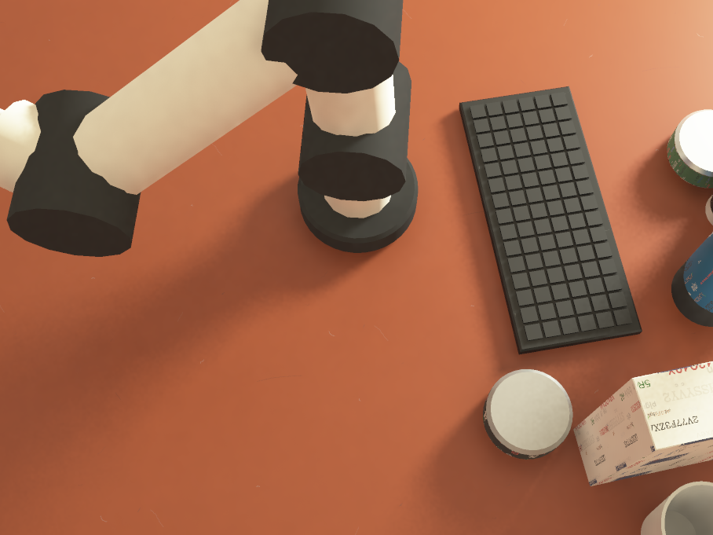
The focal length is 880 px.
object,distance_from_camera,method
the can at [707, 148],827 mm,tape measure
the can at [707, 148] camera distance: 827 mm.
